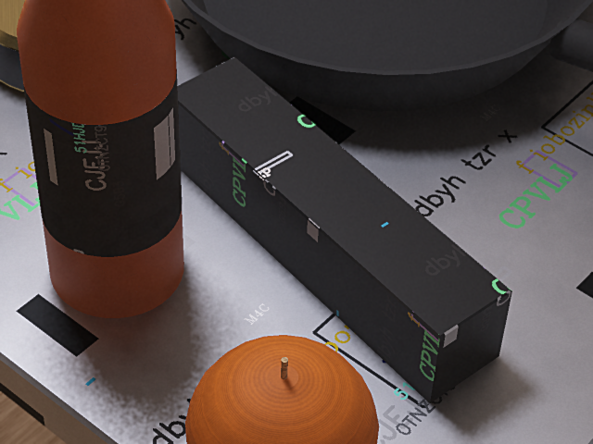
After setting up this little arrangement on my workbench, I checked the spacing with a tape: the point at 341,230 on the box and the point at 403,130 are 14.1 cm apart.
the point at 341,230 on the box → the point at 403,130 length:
14.1 cm
